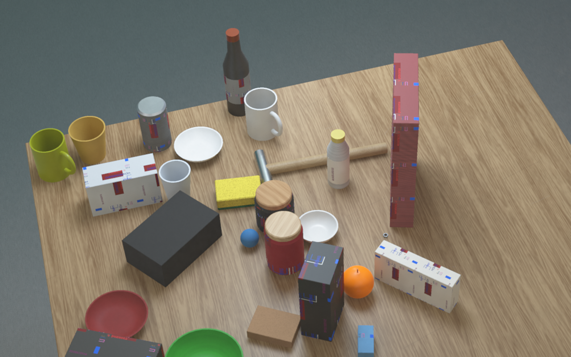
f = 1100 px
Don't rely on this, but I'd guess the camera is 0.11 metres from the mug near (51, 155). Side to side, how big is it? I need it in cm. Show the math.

Distance ≈ 245.6 cm
Endpoints: (34, 160), (67, 149)
Size in the image = √((67 - 34)² + (160 - 149)²) = 35 px
Actual size = distance · size in the image / focal length = 245.6 · 35 / 1100 = 7.8 cm
